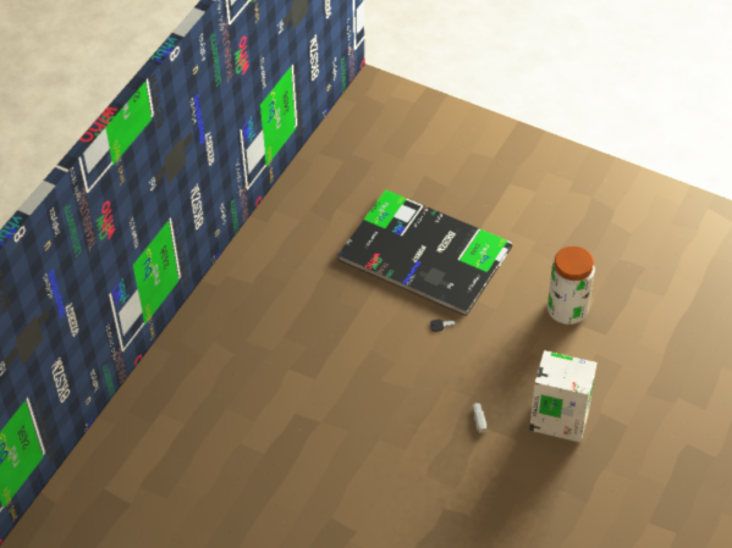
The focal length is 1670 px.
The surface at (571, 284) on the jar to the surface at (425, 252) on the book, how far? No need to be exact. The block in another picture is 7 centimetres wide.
28 centimetres.

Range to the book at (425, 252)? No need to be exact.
275 centimetres.

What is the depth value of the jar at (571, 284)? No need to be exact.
258 centimetres.

